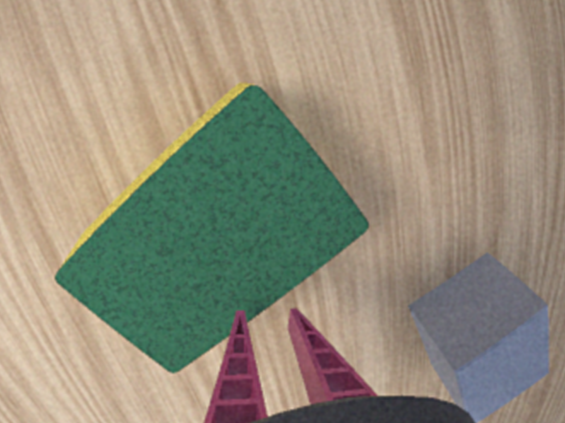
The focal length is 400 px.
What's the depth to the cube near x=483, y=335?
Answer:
16.4 centimetres
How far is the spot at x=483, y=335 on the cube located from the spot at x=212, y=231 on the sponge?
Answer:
13.3 centimetres
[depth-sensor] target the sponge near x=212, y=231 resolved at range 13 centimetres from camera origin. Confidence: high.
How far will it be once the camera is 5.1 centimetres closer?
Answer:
7.9 centimetres
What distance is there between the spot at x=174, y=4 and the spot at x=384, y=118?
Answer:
9.9 centimetres
